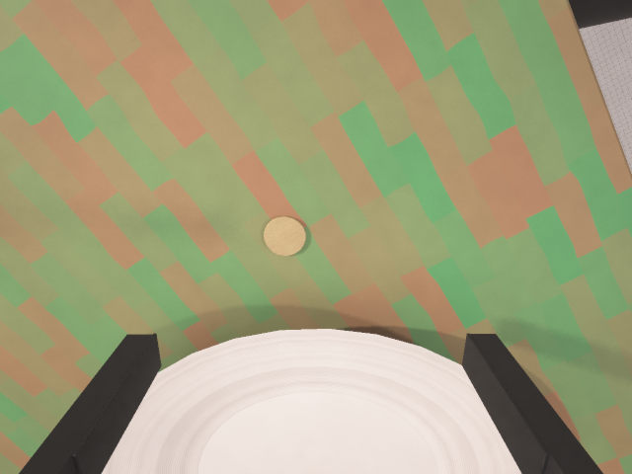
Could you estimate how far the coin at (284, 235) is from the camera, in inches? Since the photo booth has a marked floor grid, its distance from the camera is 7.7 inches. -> 7.7 inches
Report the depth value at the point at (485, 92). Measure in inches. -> 6.8 inches
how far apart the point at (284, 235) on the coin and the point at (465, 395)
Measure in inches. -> 5.1 inches
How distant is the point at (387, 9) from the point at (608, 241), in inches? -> 6.1 inches
